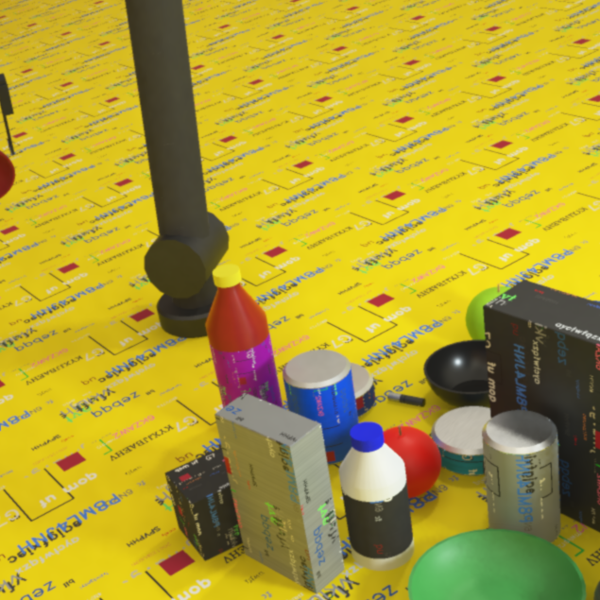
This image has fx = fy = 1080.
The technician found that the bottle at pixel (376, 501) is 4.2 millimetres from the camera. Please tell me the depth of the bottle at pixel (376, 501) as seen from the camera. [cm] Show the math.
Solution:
4.2 millimetres can't be right, so I'll go by the picture.
Physical size ≈ 6.0 cm
Edges: (343, 500), (407, 491)
Apparent size = √((407 − 343)² + (500 − 491)²) = 65 px
Distance = focal length × physical size ÷ apparent size = 1080 × 6.0 ÷ 65 = 99.7 cm
